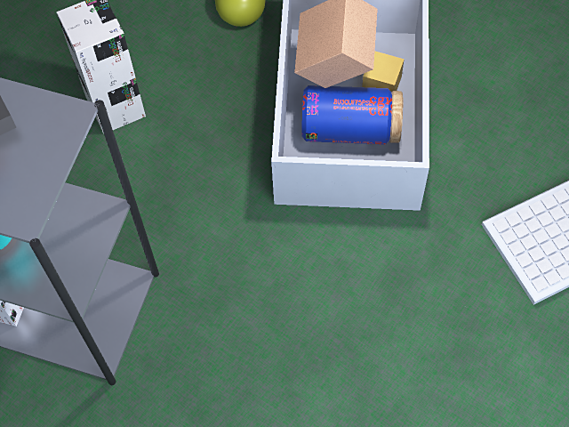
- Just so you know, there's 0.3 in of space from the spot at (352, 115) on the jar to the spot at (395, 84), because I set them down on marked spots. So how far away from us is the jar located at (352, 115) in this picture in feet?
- 4.7ft
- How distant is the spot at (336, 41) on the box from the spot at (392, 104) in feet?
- 0.4ft
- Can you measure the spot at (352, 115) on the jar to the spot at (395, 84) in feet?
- That 0.3 in doesn't fit this picture. I'd estimate 0.3ft.
